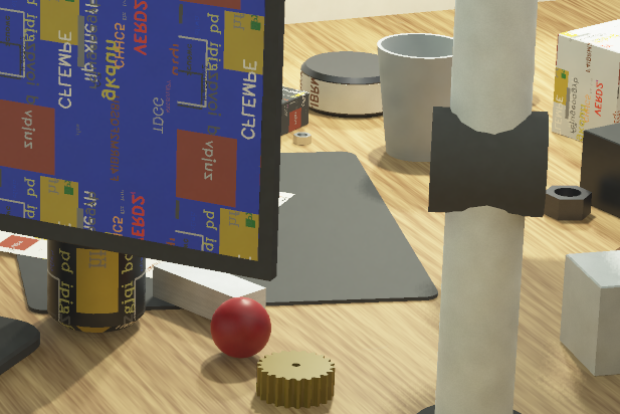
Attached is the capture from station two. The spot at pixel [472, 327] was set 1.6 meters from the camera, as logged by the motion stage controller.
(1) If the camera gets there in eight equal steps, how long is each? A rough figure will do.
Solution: That would be 0.2 meters.
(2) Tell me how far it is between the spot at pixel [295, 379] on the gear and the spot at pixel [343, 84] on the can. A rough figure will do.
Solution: 0.6 meters
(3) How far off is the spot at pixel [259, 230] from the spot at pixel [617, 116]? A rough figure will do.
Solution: Straight line: 0.6 meters.
